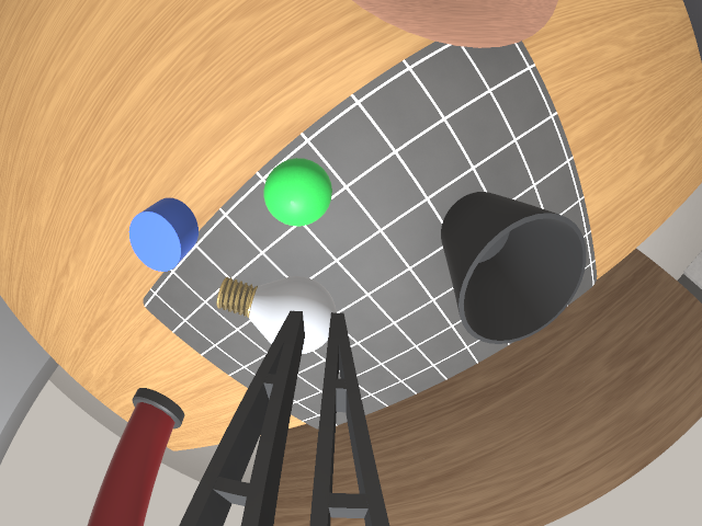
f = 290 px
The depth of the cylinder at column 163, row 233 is 17.3 cm.
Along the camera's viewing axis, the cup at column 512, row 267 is 19.9 cm out.
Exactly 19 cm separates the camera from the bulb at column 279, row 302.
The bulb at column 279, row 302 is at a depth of 19 cm.
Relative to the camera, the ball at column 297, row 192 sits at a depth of 15.6 cm.
